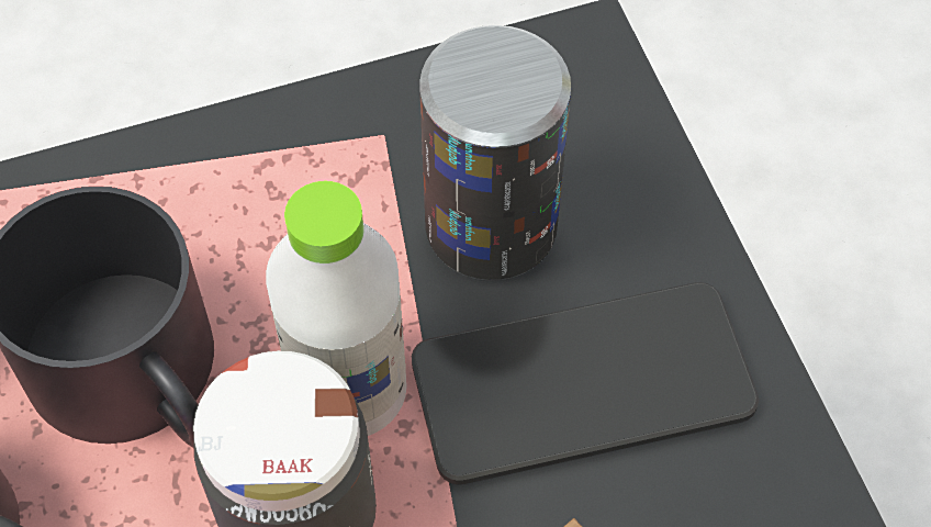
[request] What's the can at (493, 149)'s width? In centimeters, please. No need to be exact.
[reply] 6 cm
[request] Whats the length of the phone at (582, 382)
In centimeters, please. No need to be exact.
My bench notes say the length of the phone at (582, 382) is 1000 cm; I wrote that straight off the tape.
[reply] Roughly 15 cm. The 1000 cm figure must have the wrong number or unit.
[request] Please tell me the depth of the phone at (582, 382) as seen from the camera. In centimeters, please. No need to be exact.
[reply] 71 cm
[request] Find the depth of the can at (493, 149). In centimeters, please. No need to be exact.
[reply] 65 cm
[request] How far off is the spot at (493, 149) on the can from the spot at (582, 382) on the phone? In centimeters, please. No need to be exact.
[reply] 13 cm
